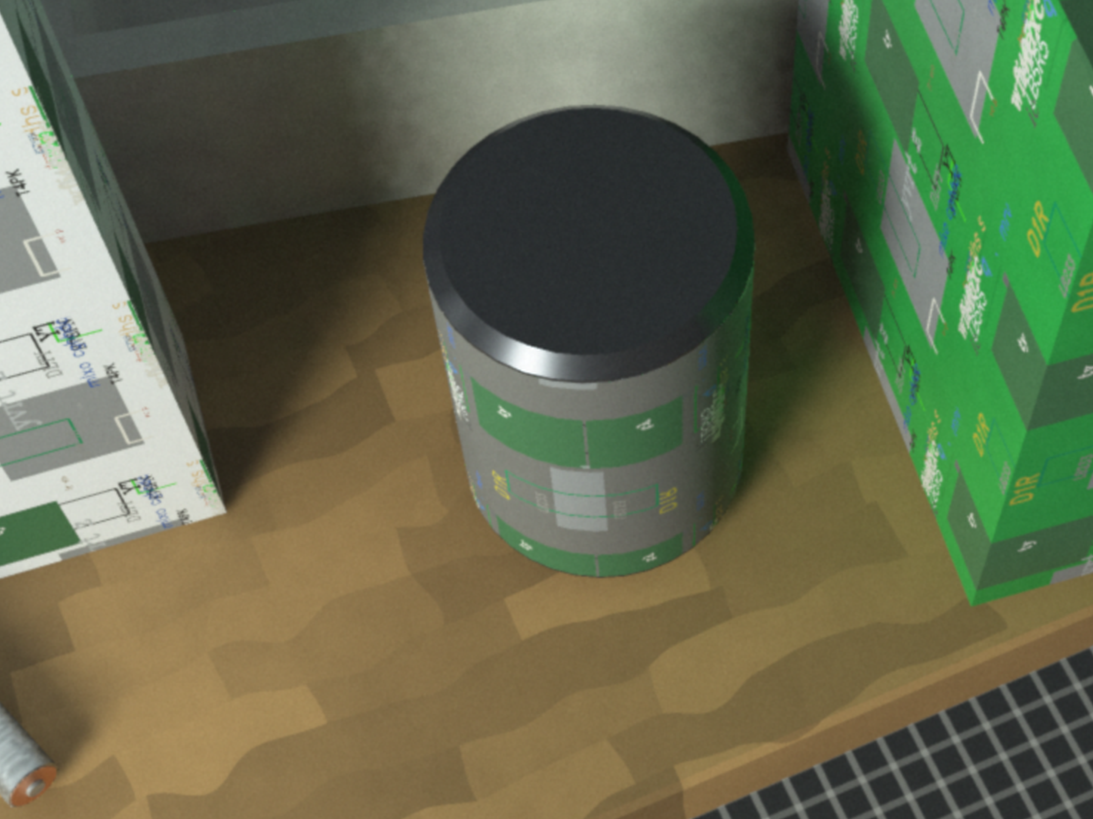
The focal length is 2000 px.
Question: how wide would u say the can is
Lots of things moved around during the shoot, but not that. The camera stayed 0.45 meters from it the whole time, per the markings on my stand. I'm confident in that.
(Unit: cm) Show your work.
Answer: Distance from the camera ≈ 45.0 cm (your figure)
Edge pixels: (440, 341), (749, 341)
Apparent size = 749 - 440 = 309 px
Actual size = distance from the camera * apparent size / focal length = 45.0 * 309 / 2000 = 7.0 cm
